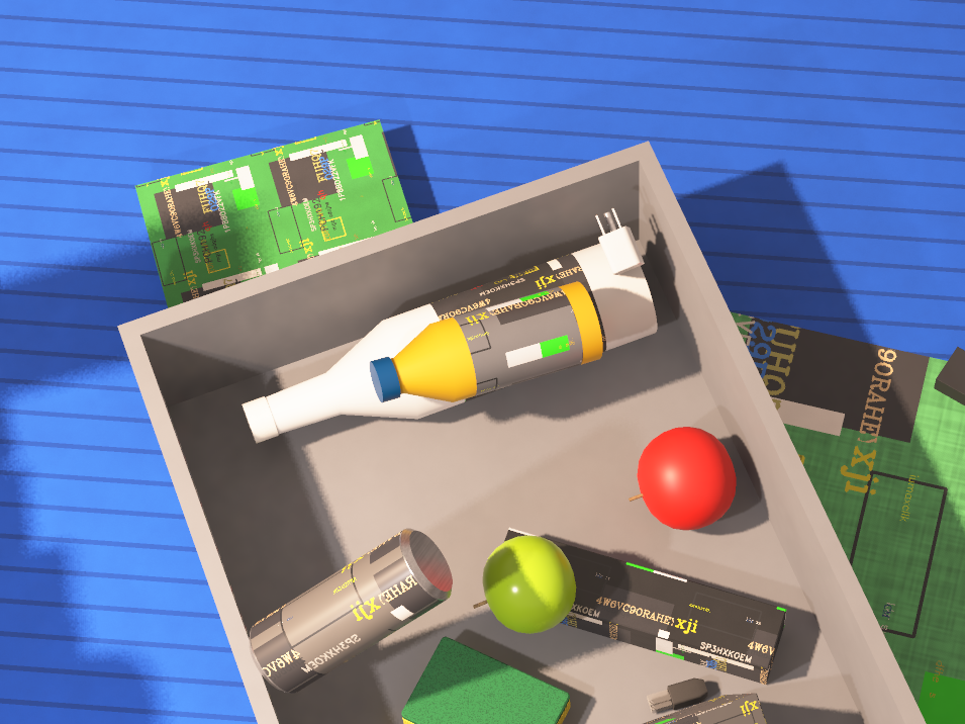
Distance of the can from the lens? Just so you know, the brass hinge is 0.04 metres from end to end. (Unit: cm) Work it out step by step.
Real span ≈ 14.1 cm
Edges: (258, 669), (442, 554)
Span in the image = √((442 − 258)² + (669 − 554)²) = 217 px
Focal length ≈ 2600 px
Depth = focal length × real span / span in the image = 2600 × 14.1 / 217 = 168.9 cm
